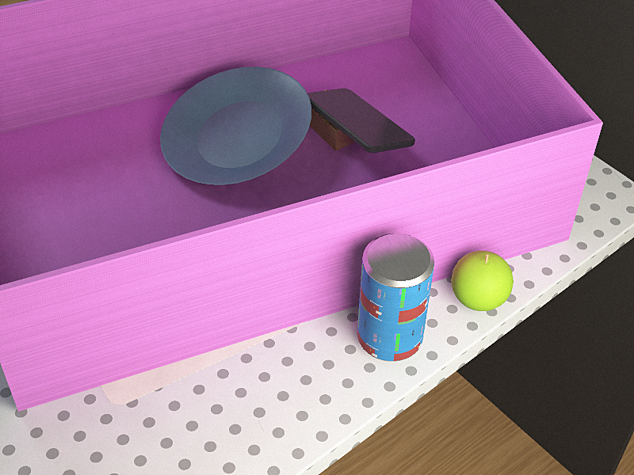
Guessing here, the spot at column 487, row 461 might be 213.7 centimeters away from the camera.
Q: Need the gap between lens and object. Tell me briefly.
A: 194.1 centimeters.
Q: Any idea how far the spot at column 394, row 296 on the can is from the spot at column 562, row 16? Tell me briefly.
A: Roughly 64.1 centimeters in a straight line.
